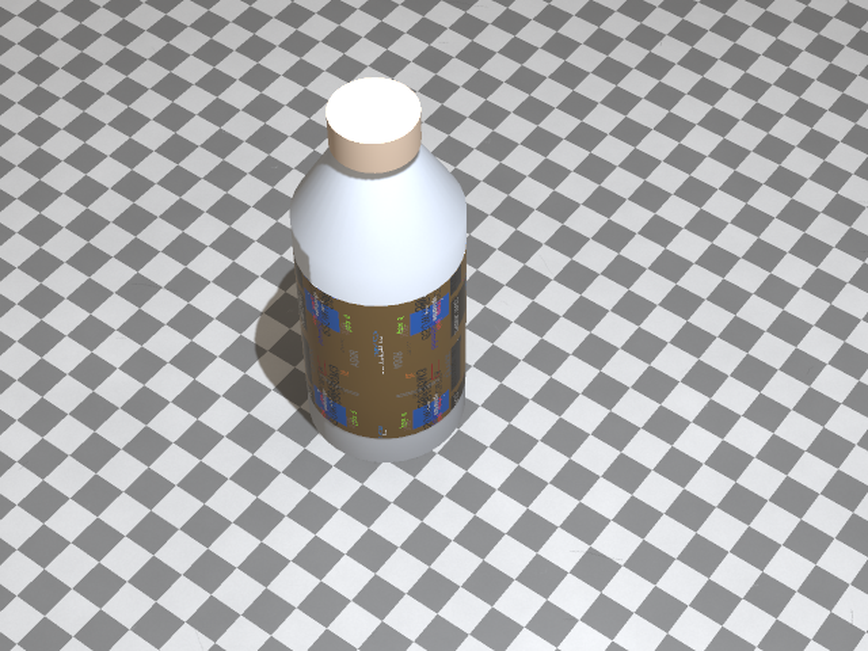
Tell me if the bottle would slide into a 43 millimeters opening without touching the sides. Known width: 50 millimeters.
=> no
